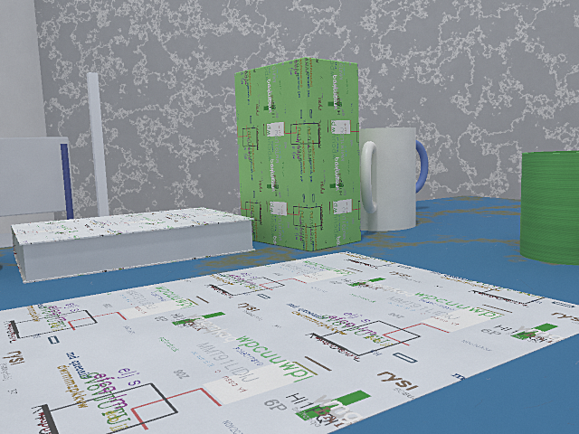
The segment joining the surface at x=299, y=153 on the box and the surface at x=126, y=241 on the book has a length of 15.3 centimeters.
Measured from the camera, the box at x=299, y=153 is 42.7 centimeters away.
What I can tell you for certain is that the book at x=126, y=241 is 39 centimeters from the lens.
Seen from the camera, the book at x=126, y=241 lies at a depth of 39 centimeters.
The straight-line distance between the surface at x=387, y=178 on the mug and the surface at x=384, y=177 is 0.3 centimeters.
